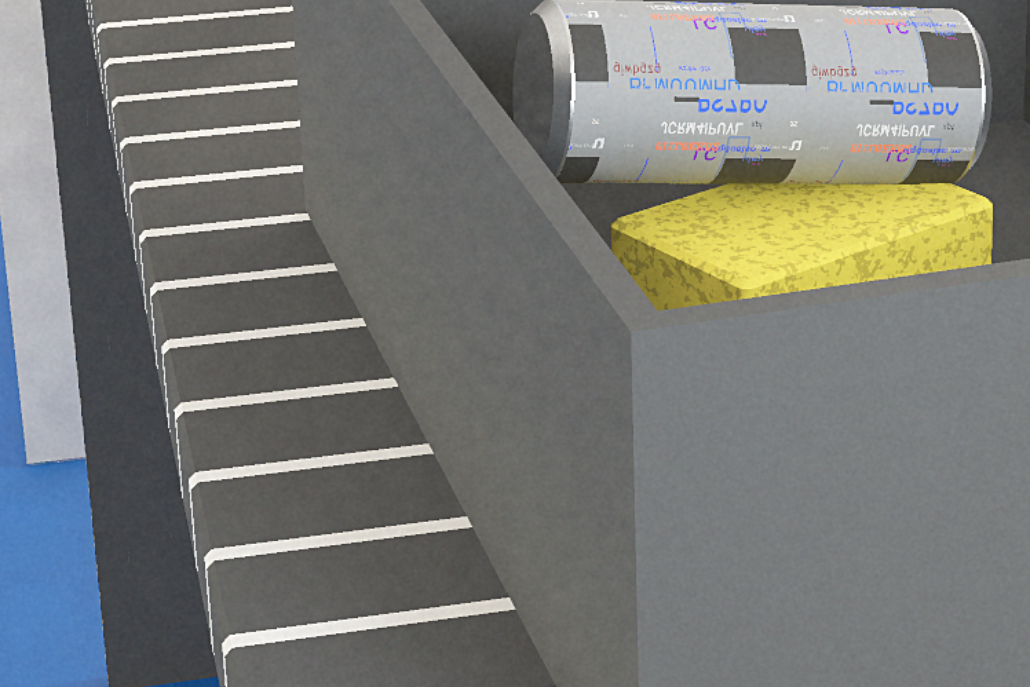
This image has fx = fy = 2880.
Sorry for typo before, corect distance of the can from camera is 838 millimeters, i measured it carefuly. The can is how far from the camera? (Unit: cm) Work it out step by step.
Depth = 83.8 cm (from the question)
Answer: 83.8 cm
